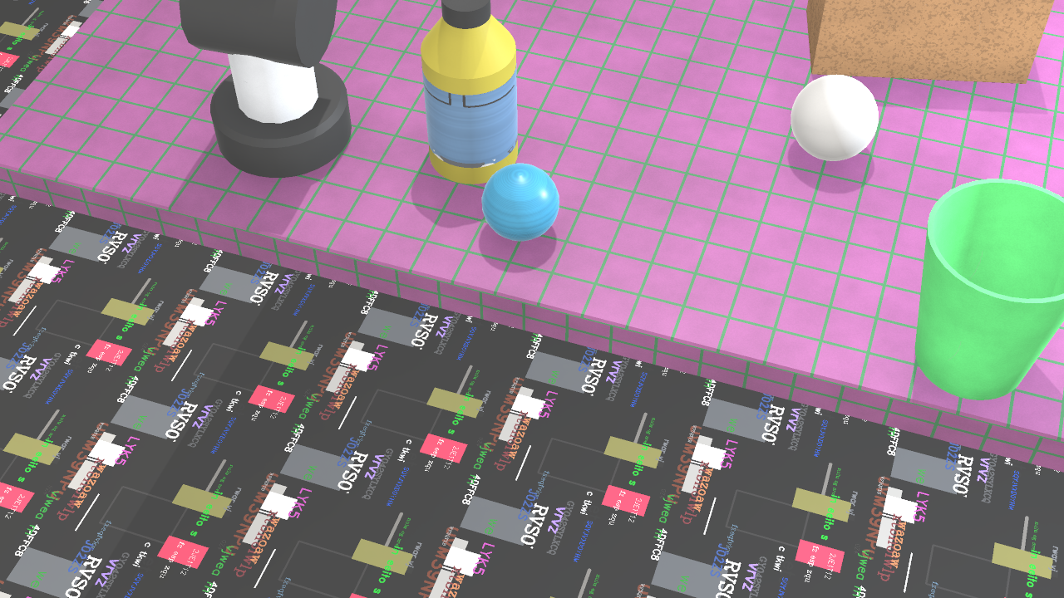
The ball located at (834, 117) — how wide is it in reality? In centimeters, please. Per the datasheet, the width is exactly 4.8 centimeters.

4.8 centimeters

